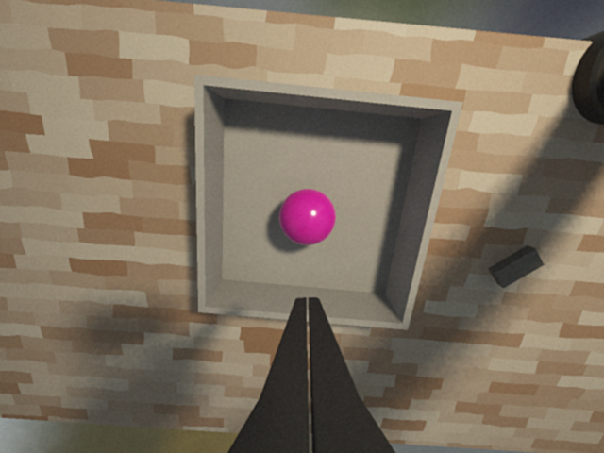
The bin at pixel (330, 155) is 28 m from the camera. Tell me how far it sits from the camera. 28 m can't be right. It looks like about 27.9 cm.
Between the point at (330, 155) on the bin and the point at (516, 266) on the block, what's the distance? It's about 24.7 cm.
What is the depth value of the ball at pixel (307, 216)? The depth is 24 cm.
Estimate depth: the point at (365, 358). I'd estimate 35.5 cm.
